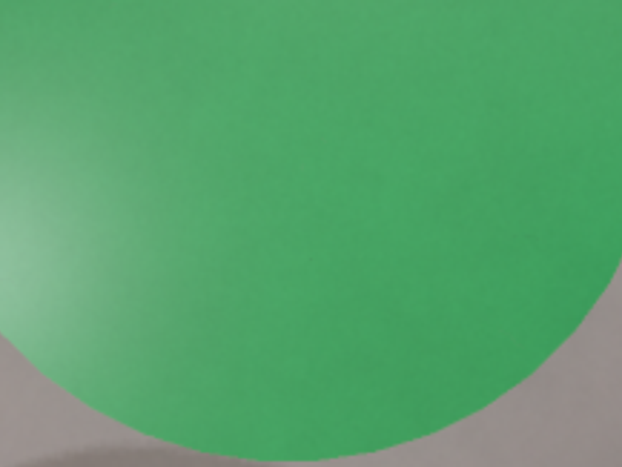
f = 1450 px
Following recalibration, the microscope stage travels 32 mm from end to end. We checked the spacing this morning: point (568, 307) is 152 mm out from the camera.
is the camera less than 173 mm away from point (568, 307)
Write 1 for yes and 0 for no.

1

